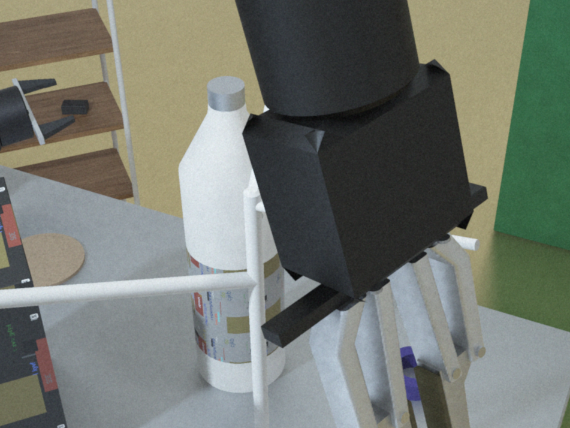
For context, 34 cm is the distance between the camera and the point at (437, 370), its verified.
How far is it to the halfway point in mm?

170 mm

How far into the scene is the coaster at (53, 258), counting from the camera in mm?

1020 mm

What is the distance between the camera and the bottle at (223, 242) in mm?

753 mm

